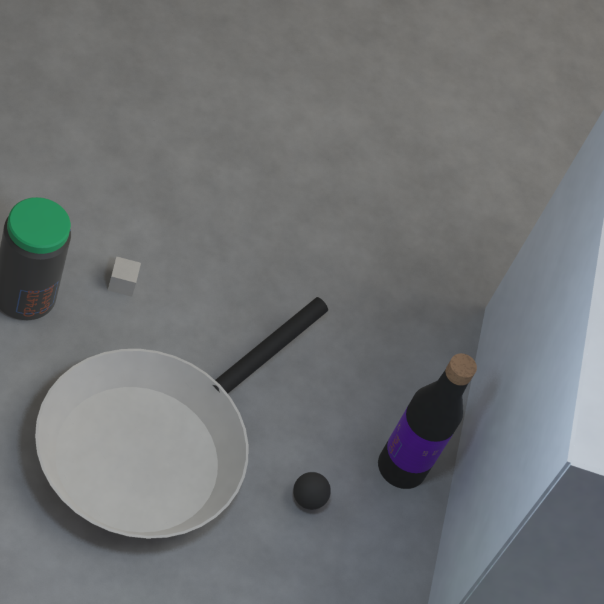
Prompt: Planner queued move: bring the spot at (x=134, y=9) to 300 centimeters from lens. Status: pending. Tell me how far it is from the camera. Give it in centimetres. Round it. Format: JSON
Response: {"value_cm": 240}

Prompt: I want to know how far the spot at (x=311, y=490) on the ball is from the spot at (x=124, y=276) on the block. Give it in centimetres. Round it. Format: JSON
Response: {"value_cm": 35}

